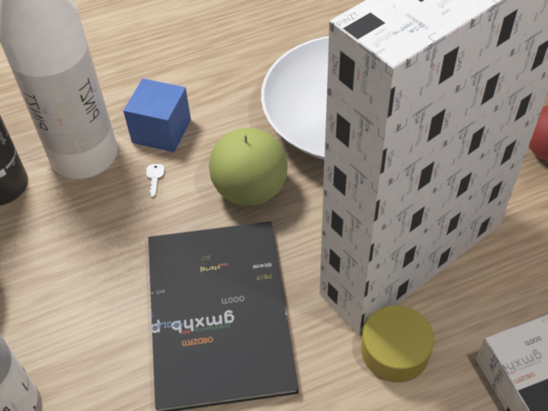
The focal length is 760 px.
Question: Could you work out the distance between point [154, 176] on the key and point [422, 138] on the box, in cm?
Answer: About 37.4 centimetres

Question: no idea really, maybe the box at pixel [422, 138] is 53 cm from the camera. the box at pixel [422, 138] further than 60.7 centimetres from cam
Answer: Nope

